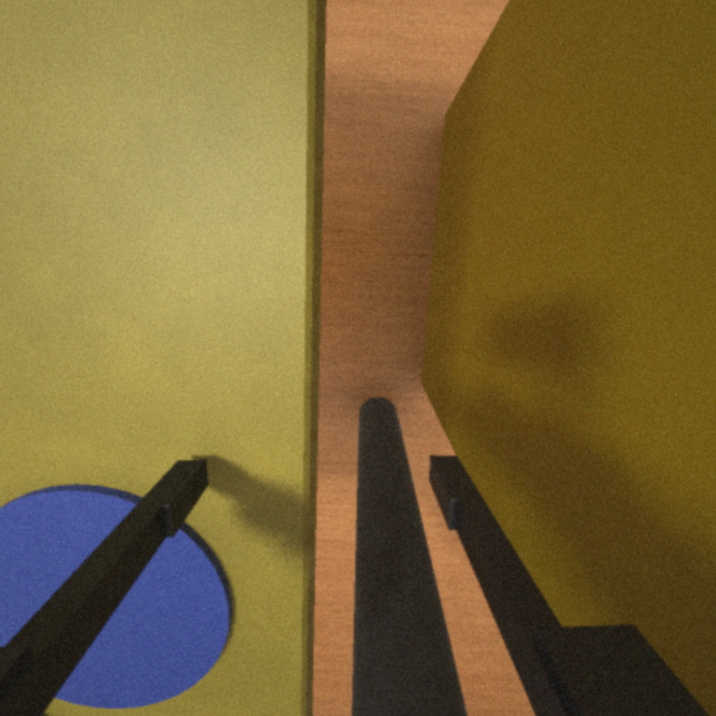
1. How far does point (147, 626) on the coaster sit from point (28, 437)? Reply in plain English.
Going straight from point (147, 626) on the coaster to point (28, 437) covers 85mm.
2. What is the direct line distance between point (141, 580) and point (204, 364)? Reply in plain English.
The Euclidean distance from point (141, 580) to point (204, 364) measures 88mm.
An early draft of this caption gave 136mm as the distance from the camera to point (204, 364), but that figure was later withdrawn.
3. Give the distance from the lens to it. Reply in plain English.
The distance from the camera to point (204, 364) is 124mm.
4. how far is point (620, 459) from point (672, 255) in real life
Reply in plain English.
In the real scene, point (672, 255) and point (620, 459) are separated by 108mm, point to point.
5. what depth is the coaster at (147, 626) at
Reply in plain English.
Along the camera's viewing axis, the coaster at (147, 626) is 147mm out.
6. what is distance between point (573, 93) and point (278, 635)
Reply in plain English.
Point (573, 93) and point (278, 635) are 372mm apart.
